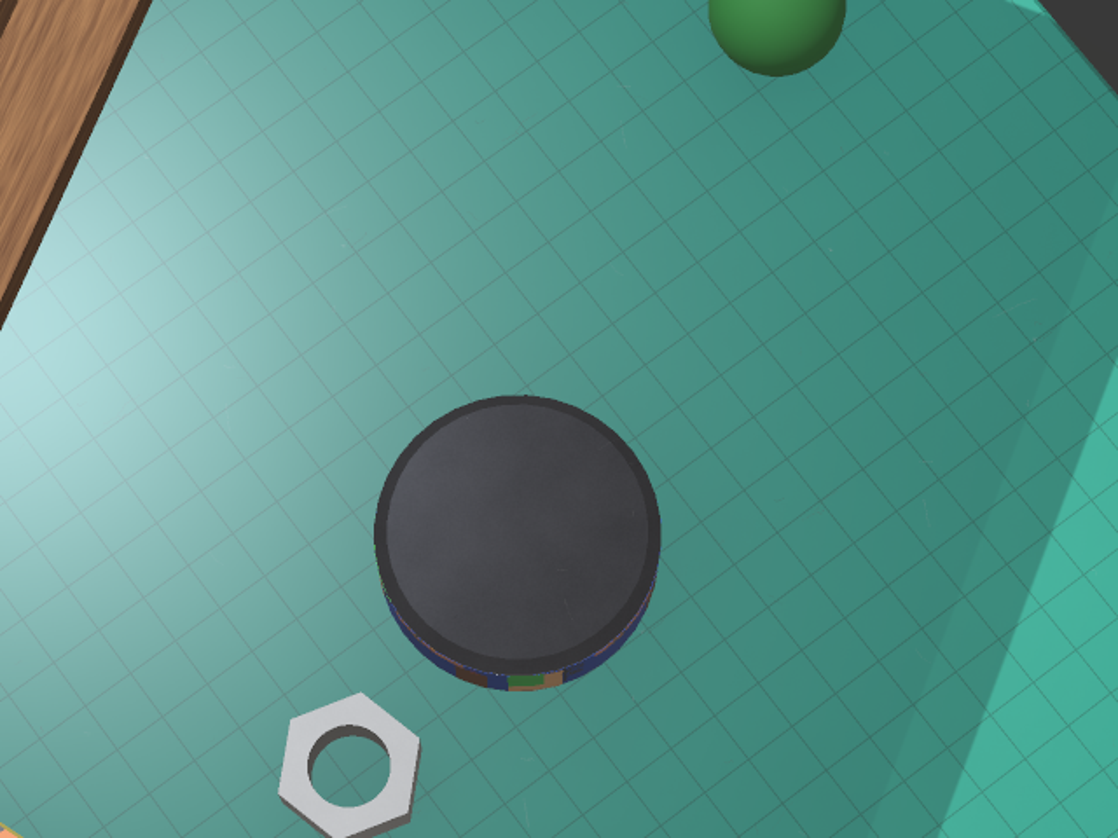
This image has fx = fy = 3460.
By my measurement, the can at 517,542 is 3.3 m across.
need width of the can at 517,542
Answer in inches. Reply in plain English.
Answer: Roughly 3.3 inches. The 3.3 m figure must have the wrong number or unit.
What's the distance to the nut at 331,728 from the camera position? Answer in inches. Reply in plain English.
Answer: It's about 40.1 inches away.
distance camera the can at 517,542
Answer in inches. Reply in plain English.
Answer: Its depth is about 40.1 inches.
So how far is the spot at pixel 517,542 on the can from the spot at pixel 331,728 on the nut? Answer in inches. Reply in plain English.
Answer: Close to 3.1 inches.
